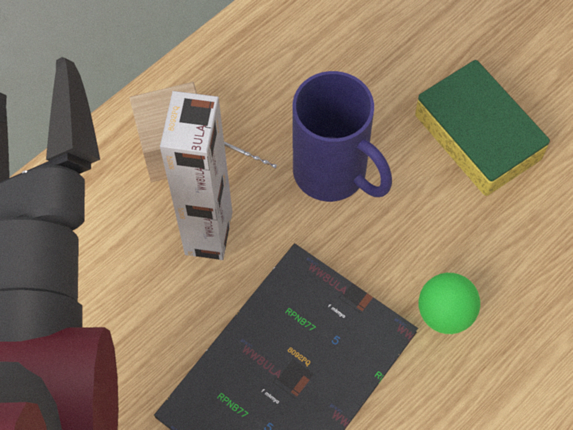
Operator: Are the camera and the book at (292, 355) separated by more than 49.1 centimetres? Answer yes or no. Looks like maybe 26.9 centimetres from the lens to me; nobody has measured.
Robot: Yes.
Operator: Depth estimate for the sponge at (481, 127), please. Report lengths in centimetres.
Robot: Roughly 100.8 centimetres.
